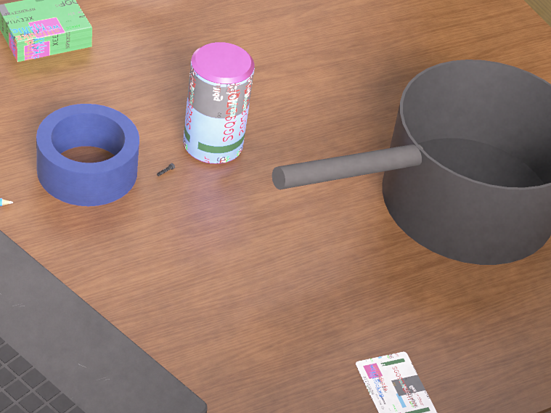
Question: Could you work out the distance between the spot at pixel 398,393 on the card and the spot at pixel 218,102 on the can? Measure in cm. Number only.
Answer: 35.4

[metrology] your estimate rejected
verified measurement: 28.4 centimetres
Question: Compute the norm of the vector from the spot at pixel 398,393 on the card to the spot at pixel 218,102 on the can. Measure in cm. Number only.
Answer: 28.4

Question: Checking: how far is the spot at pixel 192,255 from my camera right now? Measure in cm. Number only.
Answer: 102.6

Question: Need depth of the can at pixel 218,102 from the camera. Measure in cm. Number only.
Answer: 105

